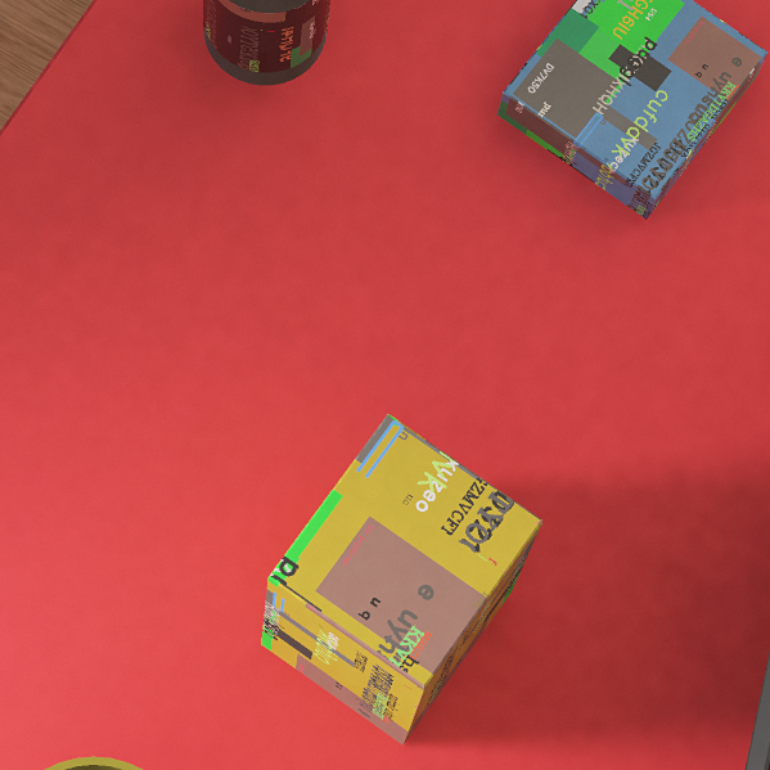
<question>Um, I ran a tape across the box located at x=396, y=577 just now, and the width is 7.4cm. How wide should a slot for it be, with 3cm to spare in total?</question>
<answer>10.4cm</answer>
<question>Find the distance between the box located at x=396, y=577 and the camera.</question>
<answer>109.5cm</answer>
